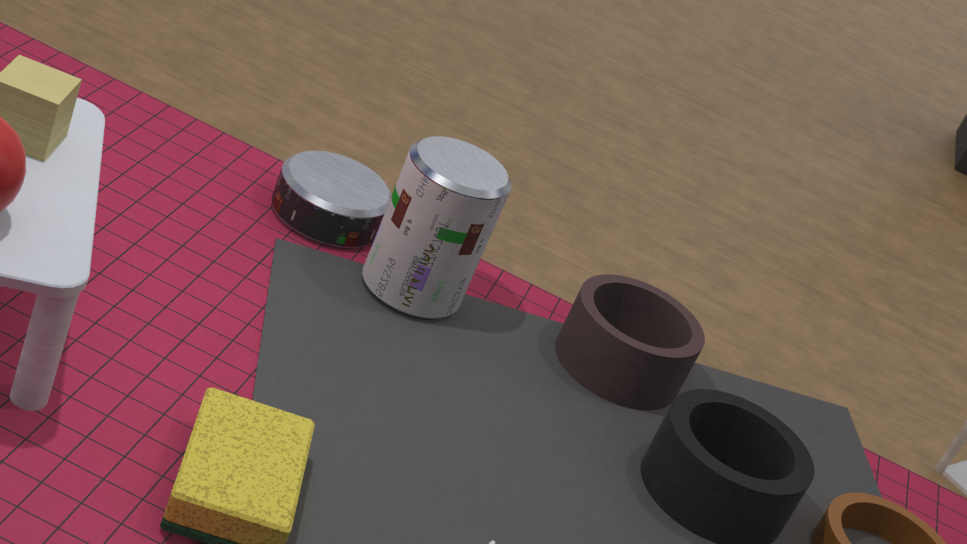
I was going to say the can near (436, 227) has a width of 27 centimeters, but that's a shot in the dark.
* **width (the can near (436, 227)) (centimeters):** 7.3
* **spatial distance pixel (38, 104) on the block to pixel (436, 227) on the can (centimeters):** 28
